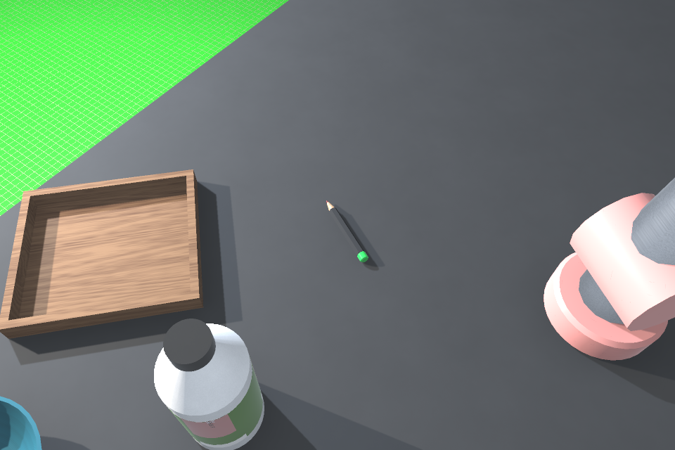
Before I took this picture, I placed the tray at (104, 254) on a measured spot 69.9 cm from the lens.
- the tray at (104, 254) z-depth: 69.9 cm
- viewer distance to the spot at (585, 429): 58.6 cm
